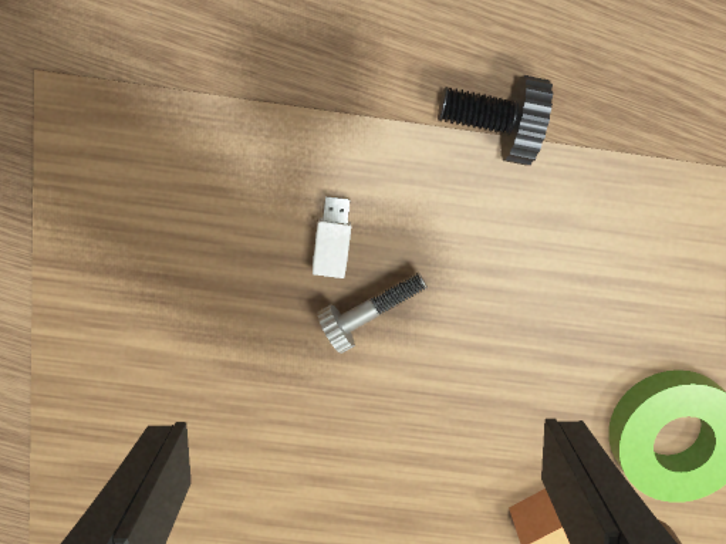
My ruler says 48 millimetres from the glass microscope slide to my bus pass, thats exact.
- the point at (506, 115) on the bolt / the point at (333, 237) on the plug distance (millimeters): 98
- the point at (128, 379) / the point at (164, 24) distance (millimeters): 177
